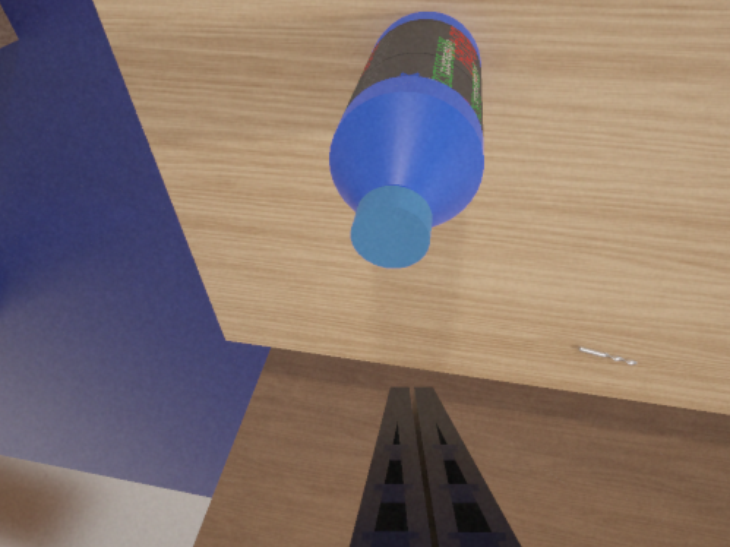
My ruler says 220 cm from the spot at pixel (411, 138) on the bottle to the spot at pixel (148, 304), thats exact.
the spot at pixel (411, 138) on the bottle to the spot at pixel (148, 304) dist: 220 cm.
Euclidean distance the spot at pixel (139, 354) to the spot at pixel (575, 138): 265 cm.
